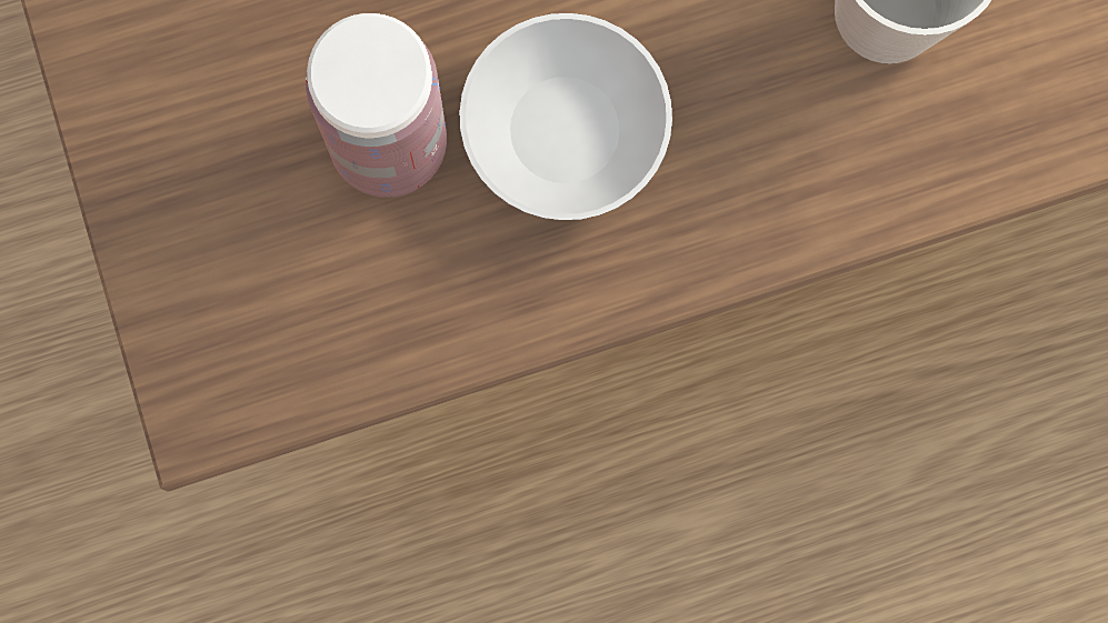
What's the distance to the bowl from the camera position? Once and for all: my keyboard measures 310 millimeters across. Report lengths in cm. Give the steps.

True size ≈ 10.8 cm
Endpoints: (460, 116), (671, 116)
Apparent size = 671 - 460 = 211 px
Focal length ≈ 2190 px
Depth = focal length × true size / apparent size = 2190 × 10.8 / 211 = 112.1 cm
